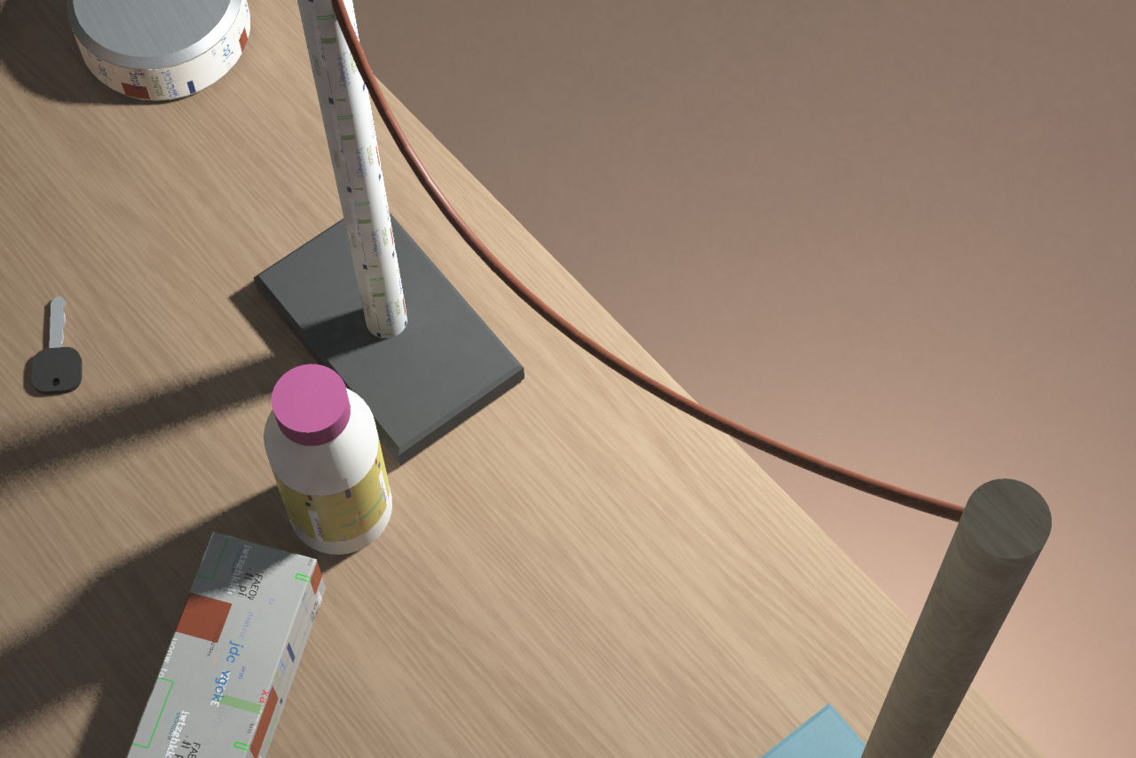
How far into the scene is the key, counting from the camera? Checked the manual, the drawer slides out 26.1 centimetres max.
Roughly 94.9 centimetres
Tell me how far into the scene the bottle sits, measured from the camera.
Roughly 83.2 centimetres
